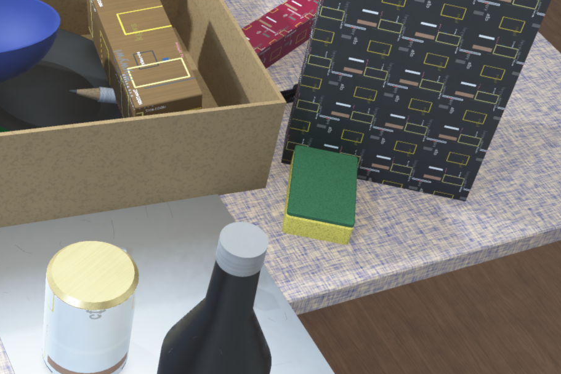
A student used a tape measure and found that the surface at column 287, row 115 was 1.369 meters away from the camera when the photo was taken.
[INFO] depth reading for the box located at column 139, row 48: 1.201 meters
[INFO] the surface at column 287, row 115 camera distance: 1.369 meters
